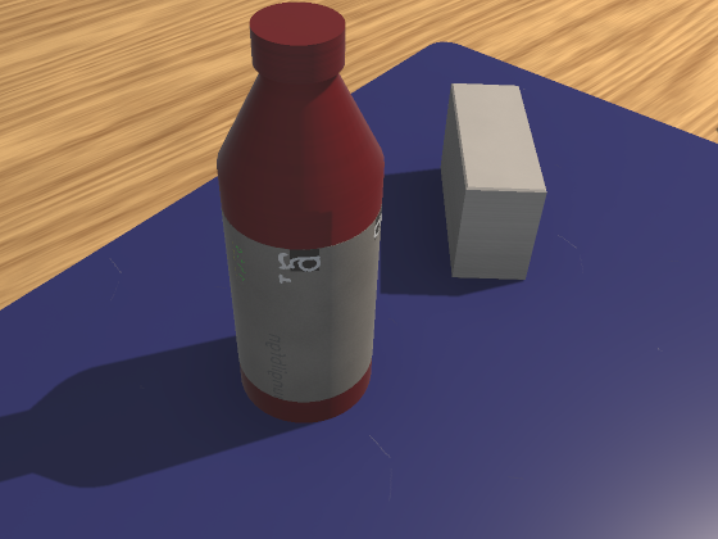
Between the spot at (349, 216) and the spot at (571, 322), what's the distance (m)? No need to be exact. 0.17
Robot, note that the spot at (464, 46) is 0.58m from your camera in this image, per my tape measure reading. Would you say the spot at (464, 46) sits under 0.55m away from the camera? no
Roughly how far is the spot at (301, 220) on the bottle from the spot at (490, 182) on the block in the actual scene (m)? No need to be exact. 0.14
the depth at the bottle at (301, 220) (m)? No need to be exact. 0.25
